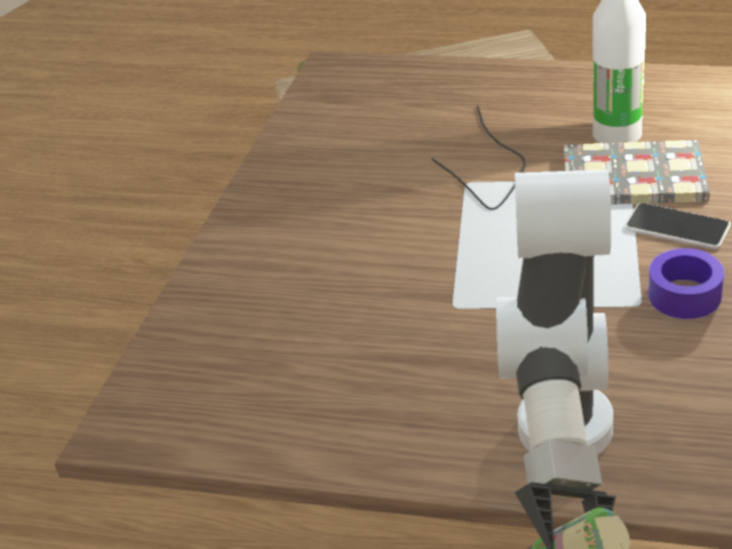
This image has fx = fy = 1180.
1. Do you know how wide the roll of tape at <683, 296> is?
0.11 m.
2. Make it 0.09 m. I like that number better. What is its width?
0.11 m.
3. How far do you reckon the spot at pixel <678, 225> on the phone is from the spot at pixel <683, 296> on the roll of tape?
0.22 m.
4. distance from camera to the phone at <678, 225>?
1.9 m.
